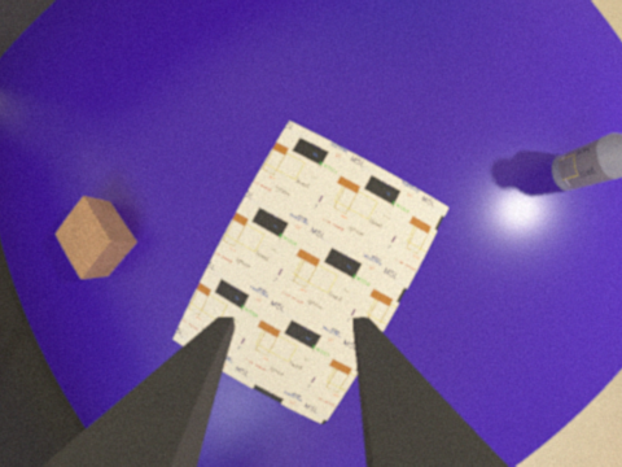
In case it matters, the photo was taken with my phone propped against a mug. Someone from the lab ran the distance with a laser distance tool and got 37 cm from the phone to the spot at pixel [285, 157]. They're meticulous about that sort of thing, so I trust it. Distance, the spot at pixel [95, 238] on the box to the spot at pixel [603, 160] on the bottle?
Approximately 56.9 cm

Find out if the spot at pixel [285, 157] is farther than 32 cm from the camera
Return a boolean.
True

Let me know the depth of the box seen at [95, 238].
Approximately 32.1 cm

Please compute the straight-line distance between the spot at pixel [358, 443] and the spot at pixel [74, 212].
Approximately 44.2 cm

